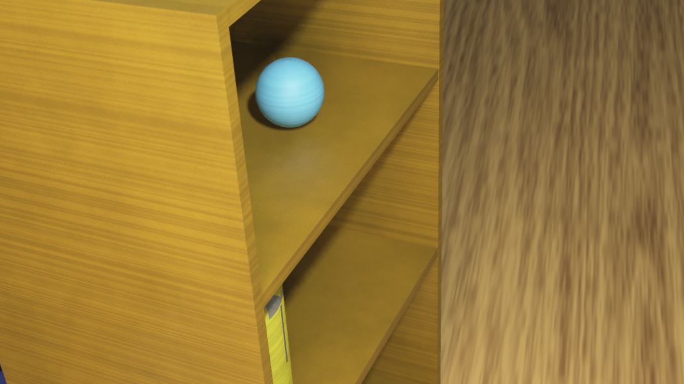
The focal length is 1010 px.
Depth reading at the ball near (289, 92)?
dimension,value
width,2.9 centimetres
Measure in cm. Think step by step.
True size ≈ 2.9 cm (as stated)
Opposite edges: (265, 116), (313, 68)
Size in pixels = √((313 - 265)² + (116 - 68)²) = 68 px
Depth = focal length × true size / size in pixels = 1010 × 2.9 / 68 = 43.1 cm
